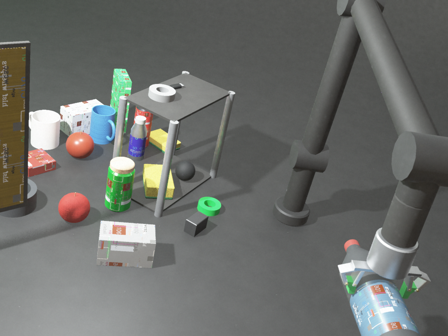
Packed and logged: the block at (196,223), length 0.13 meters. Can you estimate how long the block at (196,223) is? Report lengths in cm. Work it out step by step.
Real size = 13.0 cm (given)
So the length is 13.0 cm.
